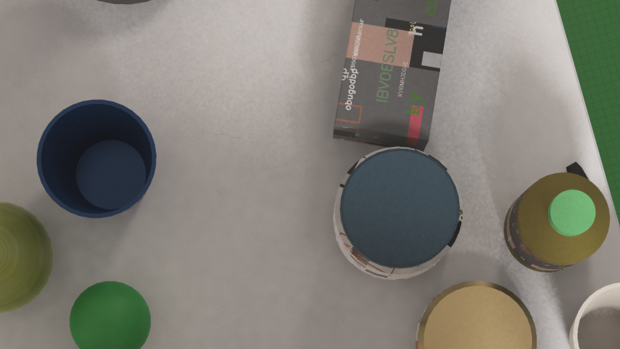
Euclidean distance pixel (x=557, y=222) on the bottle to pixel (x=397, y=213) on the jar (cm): 11
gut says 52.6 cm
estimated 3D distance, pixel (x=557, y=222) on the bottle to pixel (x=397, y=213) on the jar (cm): 11
